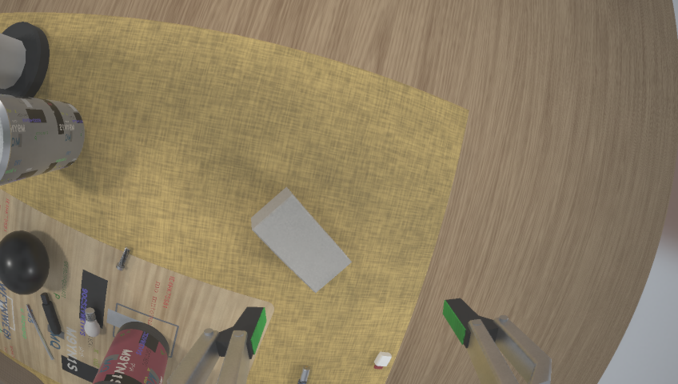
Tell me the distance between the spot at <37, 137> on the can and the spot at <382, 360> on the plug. roughly 43 centimetres
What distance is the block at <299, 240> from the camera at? The depth is 27 centimetres.
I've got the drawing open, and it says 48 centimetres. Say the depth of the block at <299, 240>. Depth: 48 centimetres.
